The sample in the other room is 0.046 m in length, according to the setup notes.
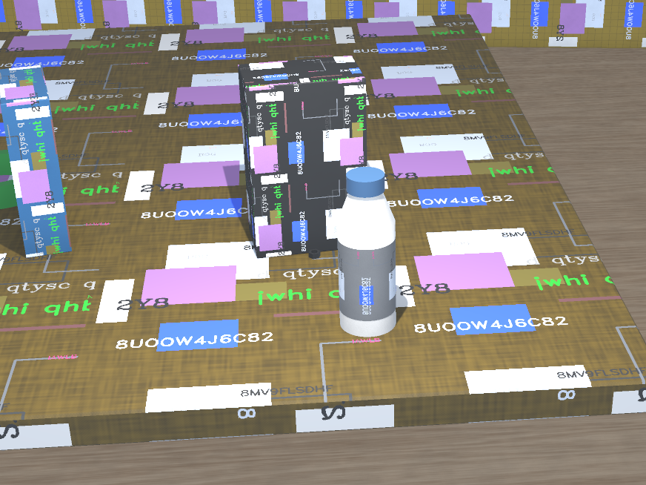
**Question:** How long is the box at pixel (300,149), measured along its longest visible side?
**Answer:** ~0.17 m

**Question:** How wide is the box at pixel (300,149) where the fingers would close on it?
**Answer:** ~0.107 m

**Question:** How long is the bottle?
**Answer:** ~0.138 m

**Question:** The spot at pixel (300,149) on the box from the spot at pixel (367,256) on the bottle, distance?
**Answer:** ~0.162 m

